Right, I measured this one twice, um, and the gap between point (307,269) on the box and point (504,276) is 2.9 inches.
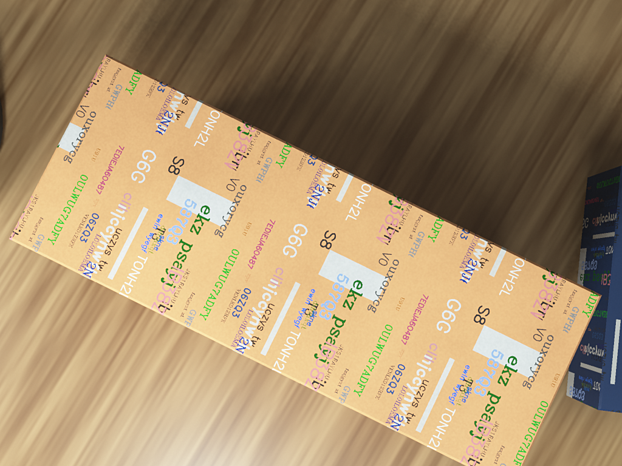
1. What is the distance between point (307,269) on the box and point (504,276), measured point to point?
2.9 inches
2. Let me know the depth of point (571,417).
14.1 inches
